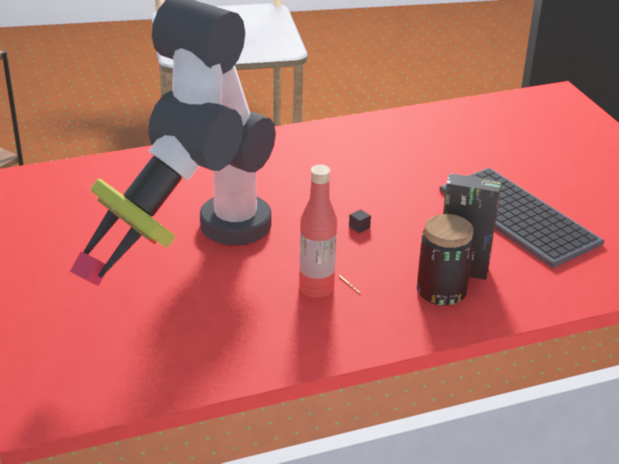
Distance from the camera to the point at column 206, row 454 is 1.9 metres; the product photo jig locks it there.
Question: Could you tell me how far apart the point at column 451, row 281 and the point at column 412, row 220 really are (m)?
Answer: 0.2 metres

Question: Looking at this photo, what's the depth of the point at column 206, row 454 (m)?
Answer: From what you told me, 1.9 metres.

